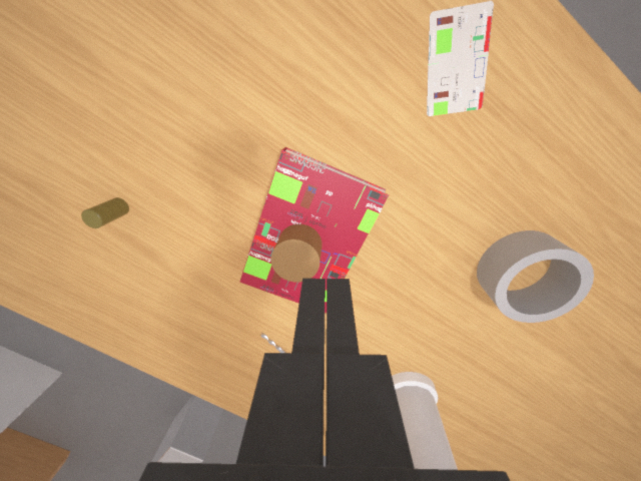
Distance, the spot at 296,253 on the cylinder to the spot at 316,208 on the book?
Approximately 5.7 cm
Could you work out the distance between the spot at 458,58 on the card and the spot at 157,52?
Approximately 29.3 cm
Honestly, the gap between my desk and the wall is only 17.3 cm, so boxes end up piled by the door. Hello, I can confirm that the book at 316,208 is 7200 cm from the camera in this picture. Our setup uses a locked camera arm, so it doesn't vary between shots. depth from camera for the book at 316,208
It looks closer to 31 cm, so I'd double-check that 7200 cm.
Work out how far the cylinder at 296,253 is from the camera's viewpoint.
Approximately 28.8 cm
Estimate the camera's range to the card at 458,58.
Approximately 25.9 cm
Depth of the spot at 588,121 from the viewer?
Approximately 27.5 cm
